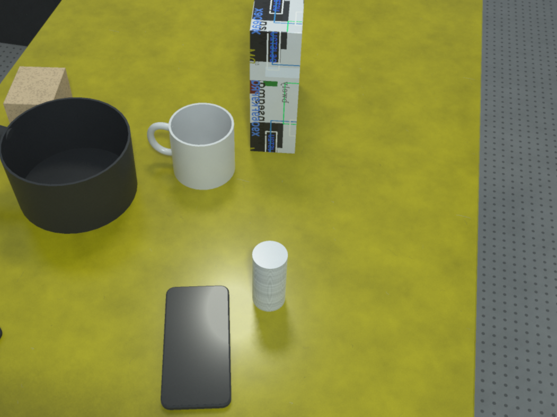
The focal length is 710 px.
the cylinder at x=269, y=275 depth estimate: 80.2 cm
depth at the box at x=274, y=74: 93.5 cm
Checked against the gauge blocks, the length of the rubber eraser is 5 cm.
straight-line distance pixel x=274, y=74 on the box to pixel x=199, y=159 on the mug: 15 cm
